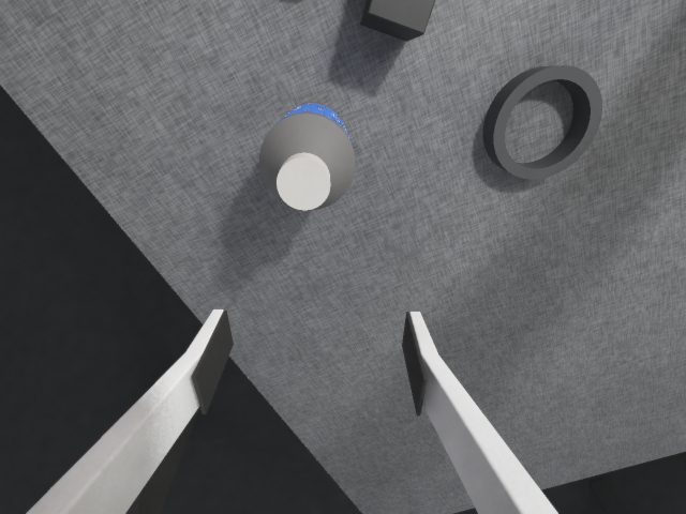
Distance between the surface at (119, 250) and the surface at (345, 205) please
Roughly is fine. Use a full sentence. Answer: From the surface at (119, 250) to the surface at (345, 205) it is 44 inches.
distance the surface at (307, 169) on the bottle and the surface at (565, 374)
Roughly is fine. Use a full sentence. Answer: The direct distance between the surface at (307, 169) on the bottle and the surface at (565, 374) works out to 20 inches.
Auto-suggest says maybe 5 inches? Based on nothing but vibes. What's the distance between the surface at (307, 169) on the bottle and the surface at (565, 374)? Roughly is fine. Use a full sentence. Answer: The distance from the surface at (307, 169) on the bottle to the surface at (565, 374) is 20 inches.
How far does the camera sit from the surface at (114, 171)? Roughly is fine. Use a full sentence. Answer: The distance from the camera to the surface at (114, 171) is 13 inches.
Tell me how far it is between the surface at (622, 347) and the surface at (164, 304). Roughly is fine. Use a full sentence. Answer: The 3D distance between the surface at (622, 347) and the surface at (164, 304) comes to 53 inches.
